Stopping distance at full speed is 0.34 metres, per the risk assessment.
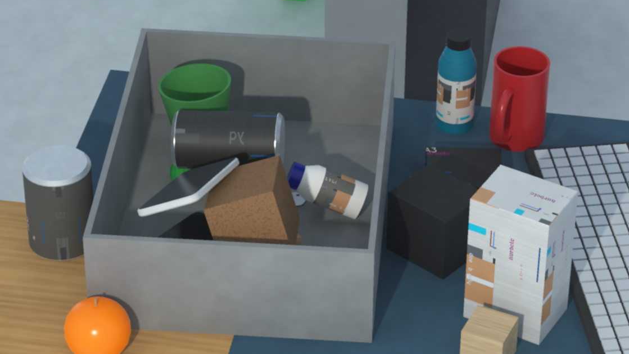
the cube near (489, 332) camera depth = 2.22 metres
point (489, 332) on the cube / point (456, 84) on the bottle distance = 0.42 metres
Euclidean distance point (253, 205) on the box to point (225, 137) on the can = 0.18 metres
